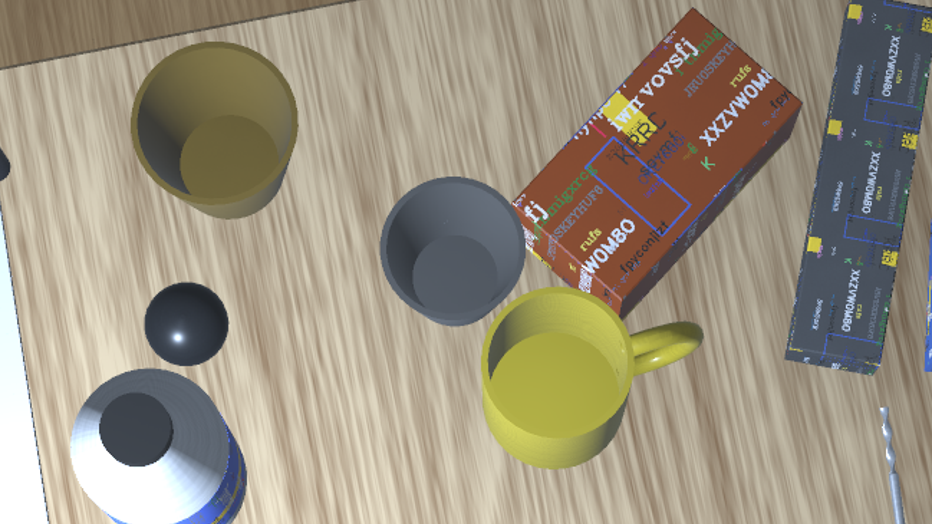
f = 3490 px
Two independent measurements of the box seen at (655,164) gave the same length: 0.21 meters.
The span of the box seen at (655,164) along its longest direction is 0.21 meters.
